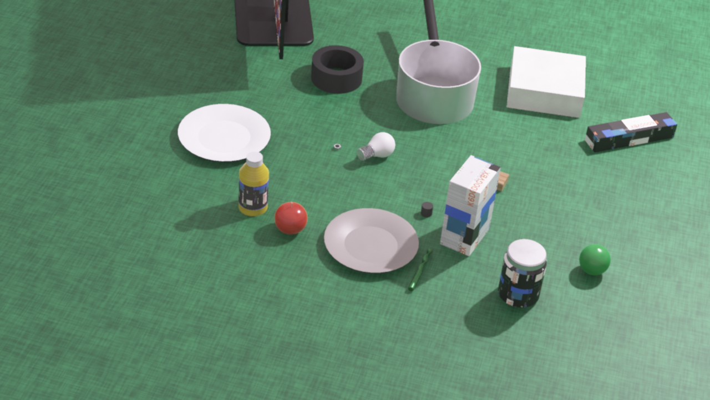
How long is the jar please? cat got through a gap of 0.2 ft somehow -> about 0.4 ft
